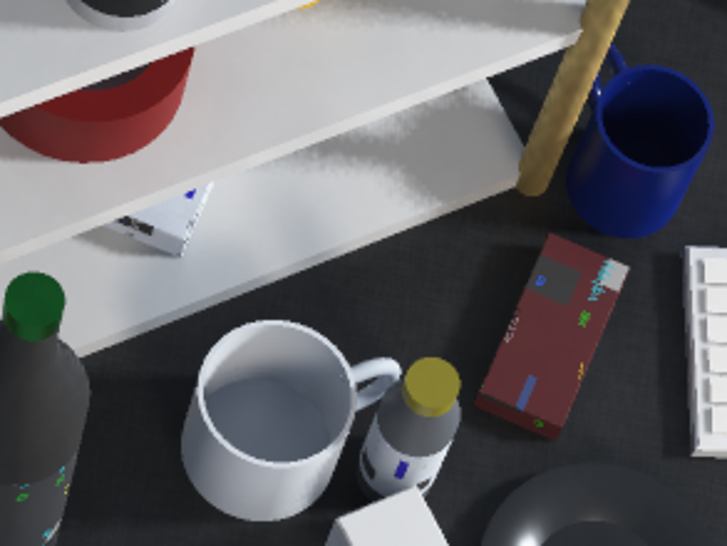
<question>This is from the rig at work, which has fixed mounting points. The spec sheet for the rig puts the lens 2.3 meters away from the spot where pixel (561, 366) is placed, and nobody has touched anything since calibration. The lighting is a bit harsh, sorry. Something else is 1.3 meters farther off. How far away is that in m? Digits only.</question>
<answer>3.6</answer>
